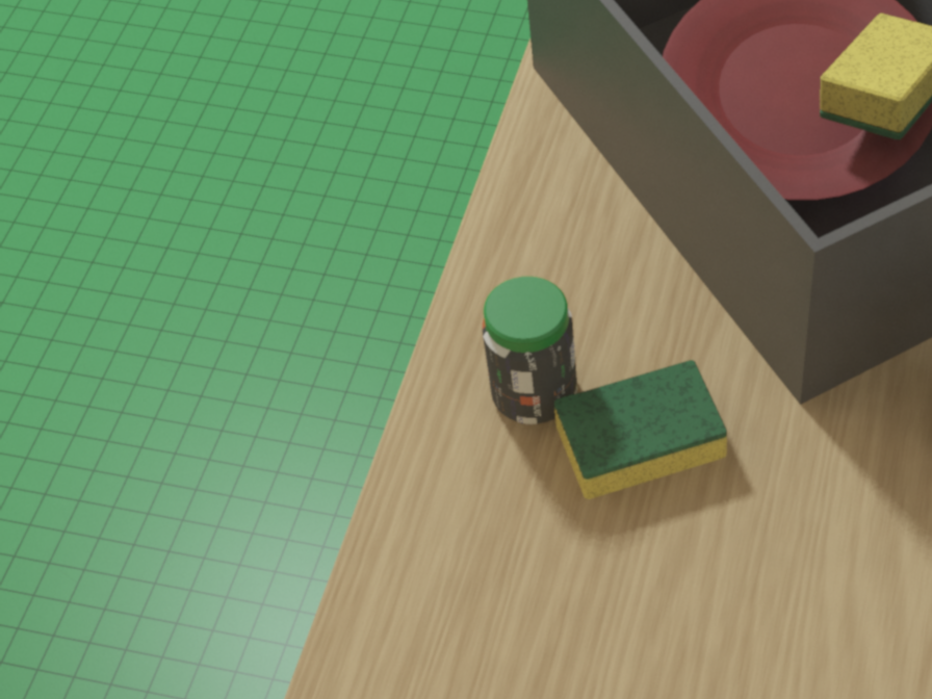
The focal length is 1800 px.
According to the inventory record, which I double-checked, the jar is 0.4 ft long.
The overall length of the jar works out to 0.4 ft.
